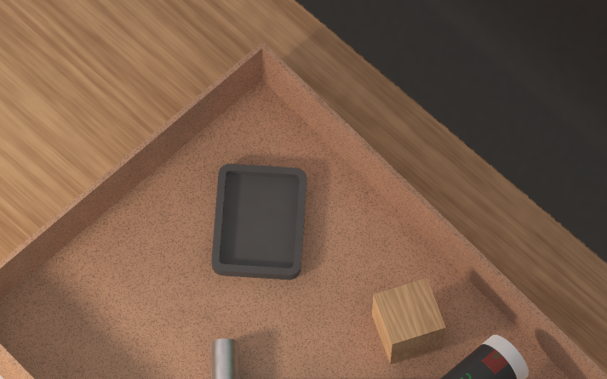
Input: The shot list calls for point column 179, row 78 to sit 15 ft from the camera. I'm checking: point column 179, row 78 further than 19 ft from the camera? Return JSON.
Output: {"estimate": false}
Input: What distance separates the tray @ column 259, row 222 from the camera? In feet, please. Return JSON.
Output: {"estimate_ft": 12.5}
